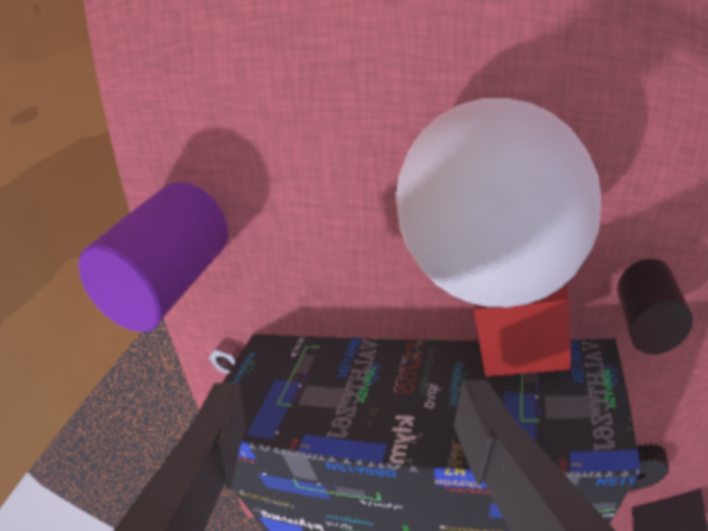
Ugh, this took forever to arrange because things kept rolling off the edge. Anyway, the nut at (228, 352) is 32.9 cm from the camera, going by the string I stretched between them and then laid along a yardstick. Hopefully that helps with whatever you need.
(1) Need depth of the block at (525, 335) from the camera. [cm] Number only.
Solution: 20.4
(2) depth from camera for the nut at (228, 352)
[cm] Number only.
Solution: 32.9
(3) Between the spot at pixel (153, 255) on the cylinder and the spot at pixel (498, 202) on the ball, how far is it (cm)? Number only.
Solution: 16.6
